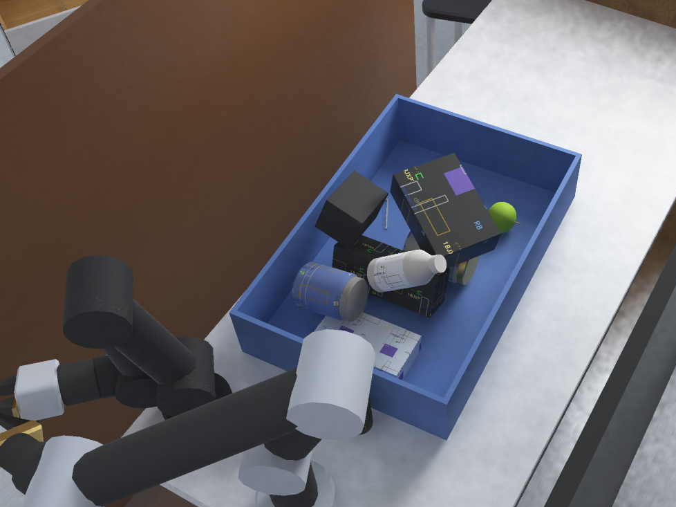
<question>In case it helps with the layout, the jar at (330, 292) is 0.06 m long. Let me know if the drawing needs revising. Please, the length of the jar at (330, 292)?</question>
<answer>0.06 m</answer>
